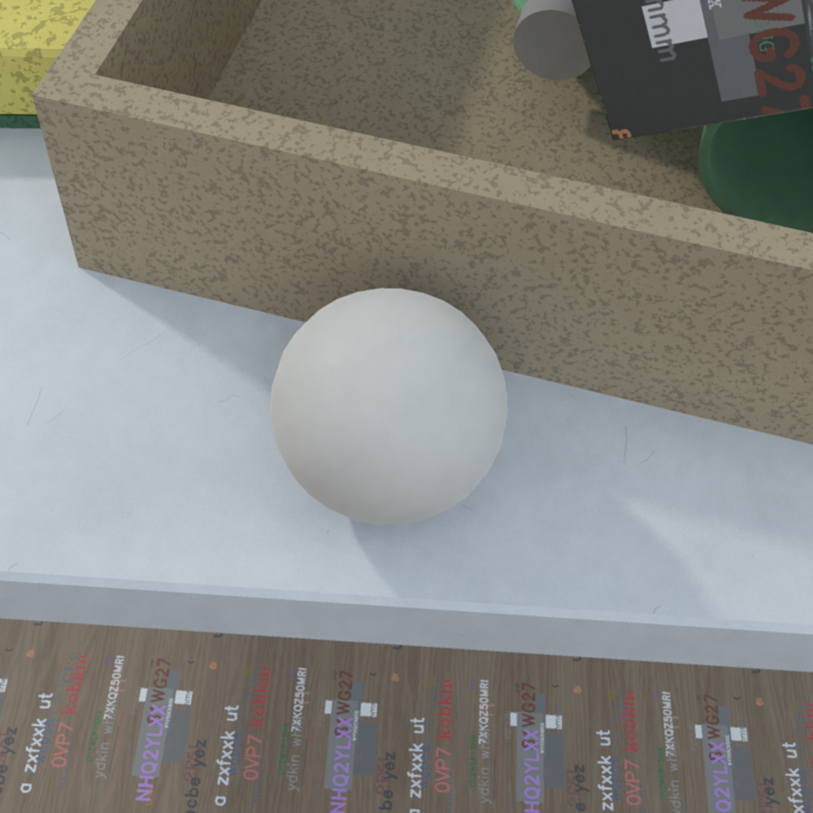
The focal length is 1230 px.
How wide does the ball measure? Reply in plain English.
The ball measures 6.5 centimetres across.
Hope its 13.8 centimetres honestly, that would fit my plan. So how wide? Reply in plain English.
In reality, the ball is 6.5 centimetres wide.
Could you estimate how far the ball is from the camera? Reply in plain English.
Along the camera's viewing axis, the ball is 31.4 centimetres out.
